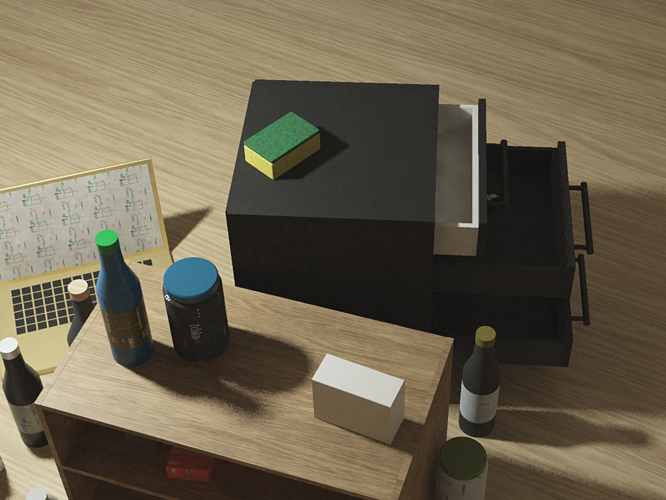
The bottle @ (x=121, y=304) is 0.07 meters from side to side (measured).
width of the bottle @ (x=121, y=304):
0.07 meters.
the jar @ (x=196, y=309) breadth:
0.1 meters.
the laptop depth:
2.58 meters.
